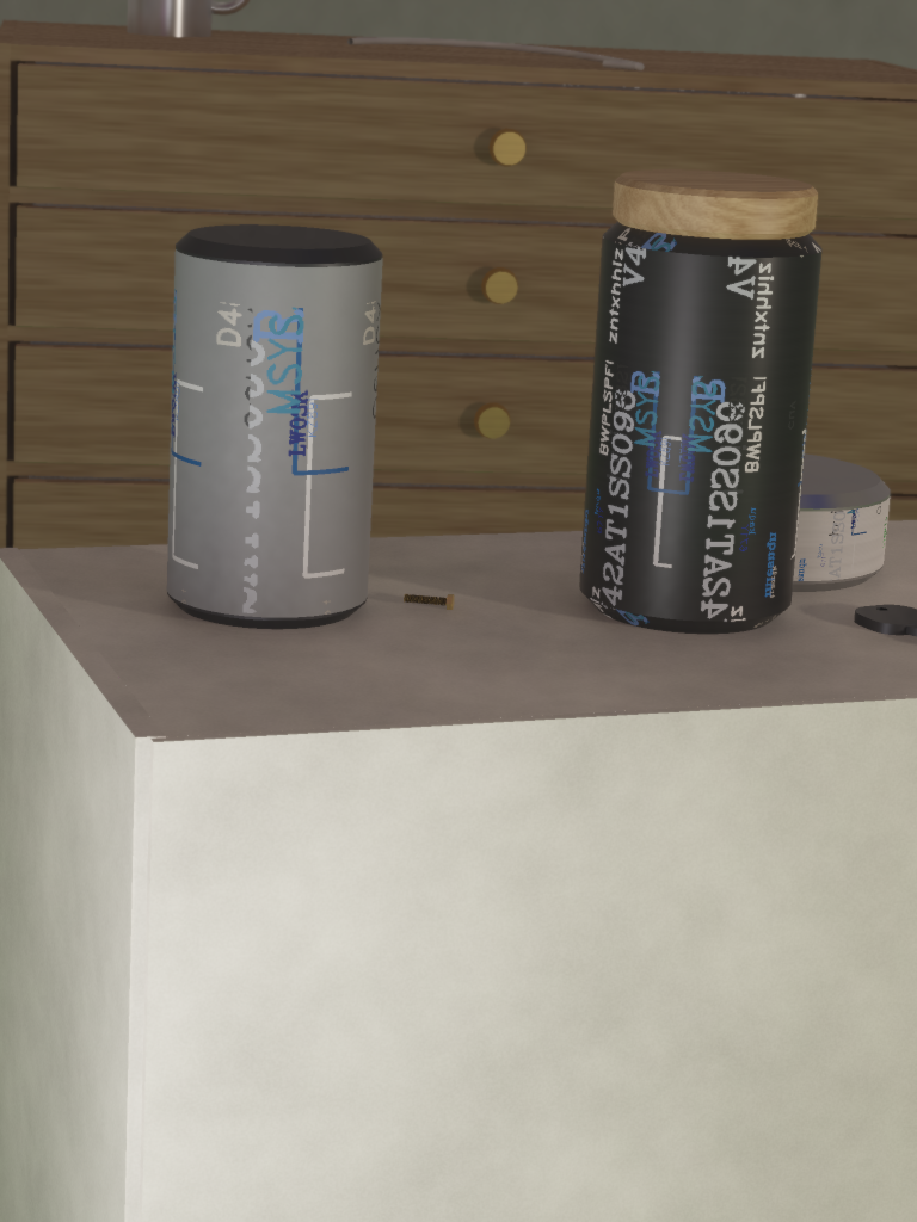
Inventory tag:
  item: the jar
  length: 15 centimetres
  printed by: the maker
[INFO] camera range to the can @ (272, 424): 83.3 centimetres
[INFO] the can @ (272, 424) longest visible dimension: 13 centimetres
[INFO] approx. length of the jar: 15 centimetres
